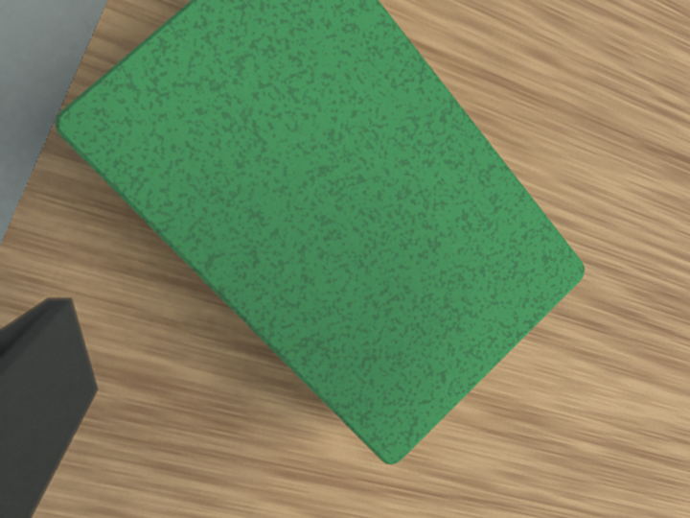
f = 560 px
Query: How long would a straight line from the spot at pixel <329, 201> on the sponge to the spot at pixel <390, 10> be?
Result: Around 6.9 centimetres
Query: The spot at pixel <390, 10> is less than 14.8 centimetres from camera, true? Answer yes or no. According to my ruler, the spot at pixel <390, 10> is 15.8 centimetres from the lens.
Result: No
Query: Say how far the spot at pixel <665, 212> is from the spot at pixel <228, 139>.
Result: Around 14.6 centimetres
